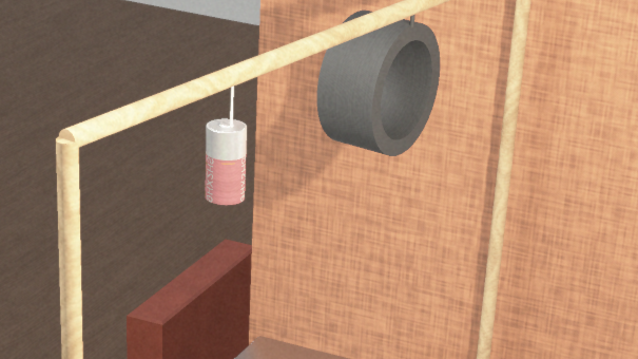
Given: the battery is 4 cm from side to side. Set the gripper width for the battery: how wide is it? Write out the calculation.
Actual size ≈ 4.0 cm (your figure)
No estimate is needed, so the answer is 4.0 cm.
